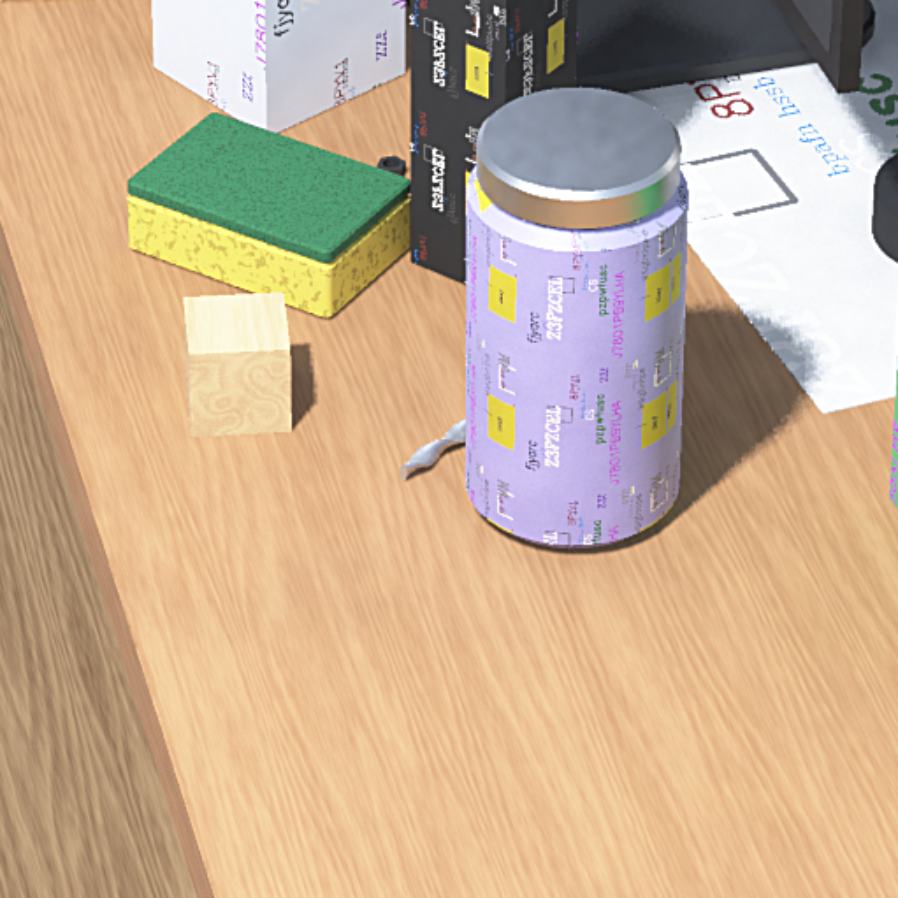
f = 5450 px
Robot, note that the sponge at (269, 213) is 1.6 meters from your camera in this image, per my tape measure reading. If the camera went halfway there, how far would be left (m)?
0.8 meters
